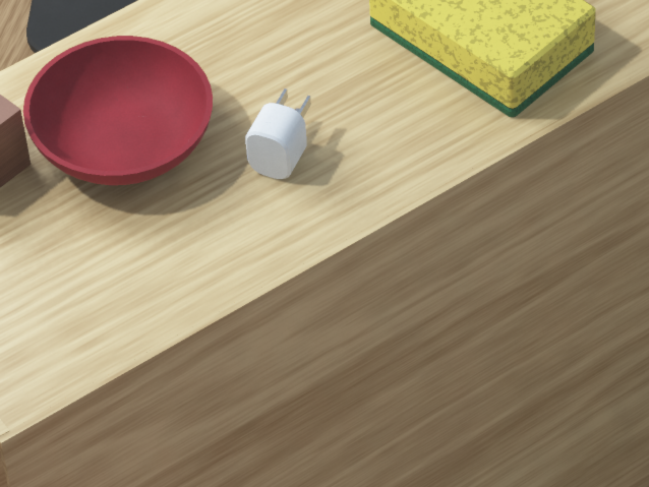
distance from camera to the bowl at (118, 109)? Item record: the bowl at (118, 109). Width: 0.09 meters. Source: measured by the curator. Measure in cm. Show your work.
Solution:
True span: about 9.0 cm (as stated)
Opposite edges: (23, 110), (211, 110)
Span in pixels = 211 - 23 = 188 px
Focal length: about 2960 px
Depth = focal length * true span / span in pixels = 2960 * 9.0 / 188 = 141.7 cm
